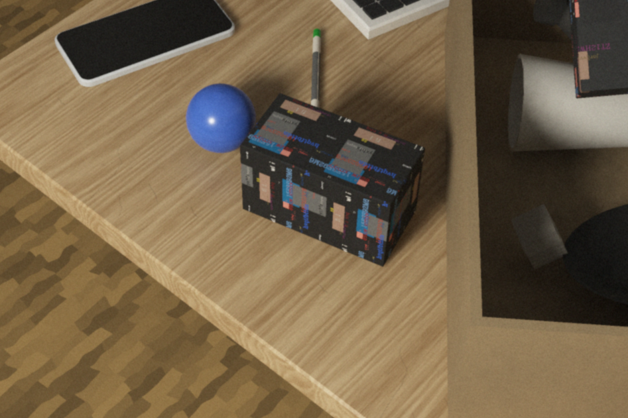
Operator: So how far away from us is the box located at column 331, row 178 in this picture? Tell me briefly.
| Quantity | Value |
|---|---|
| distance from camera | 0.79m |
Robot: No need to estimate: it's 0.79m.
